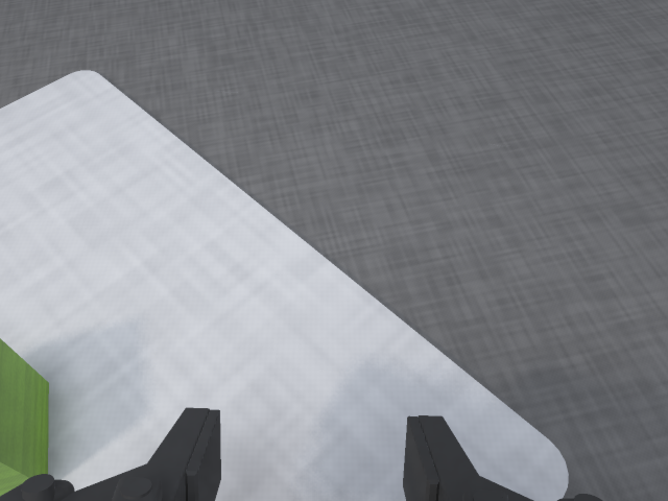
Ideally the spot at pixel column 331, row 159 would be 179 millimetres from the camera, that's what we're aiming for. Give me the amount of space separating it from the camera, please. 214 millimetres
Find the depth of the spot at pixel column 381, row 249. 188 millimetres
